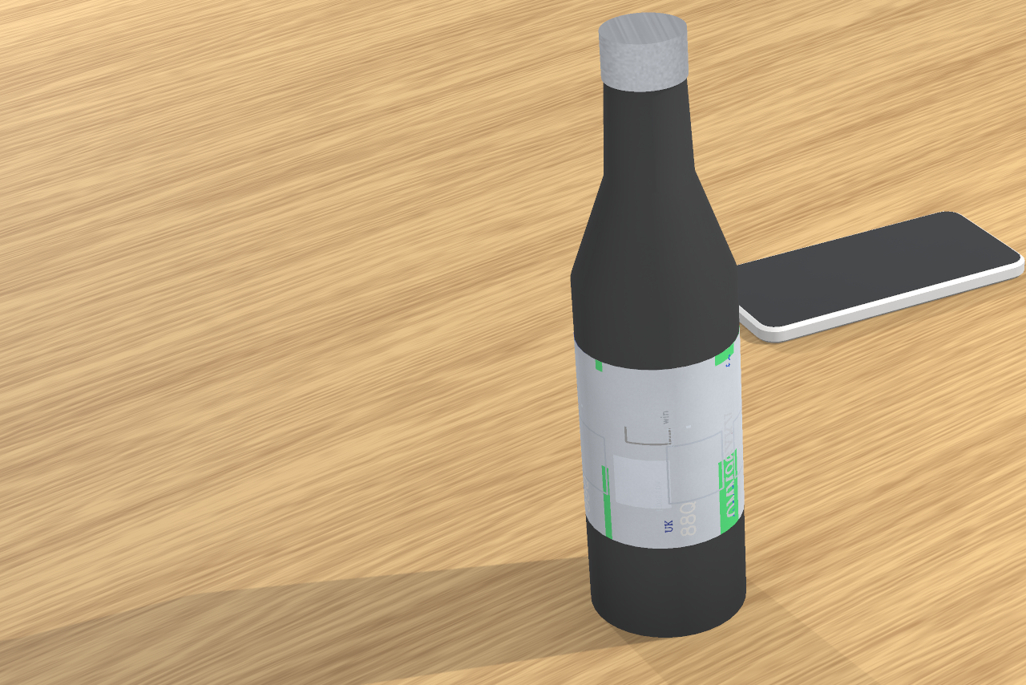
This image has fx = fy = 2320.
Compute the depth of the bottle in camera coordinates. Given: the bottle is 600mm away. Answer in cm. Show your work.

Depth ≈ 60.0 cm (given)
Answer: 60.0 cm
